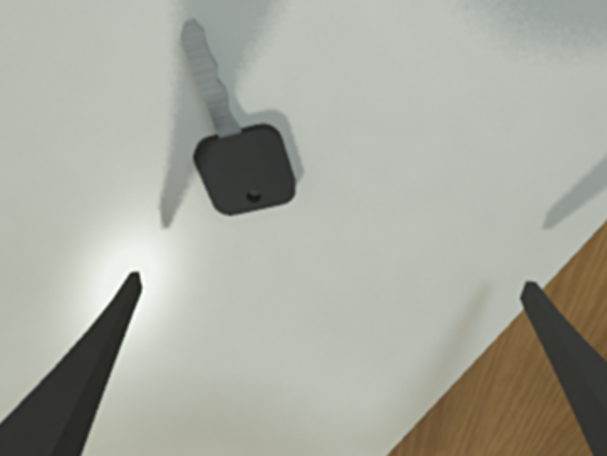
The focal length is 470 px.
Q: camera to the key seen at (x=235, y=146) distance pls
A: Estimated at 4.7 inches.
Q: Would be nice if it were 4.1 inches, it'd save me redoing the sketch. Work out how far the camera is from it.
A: 4.7 inches.
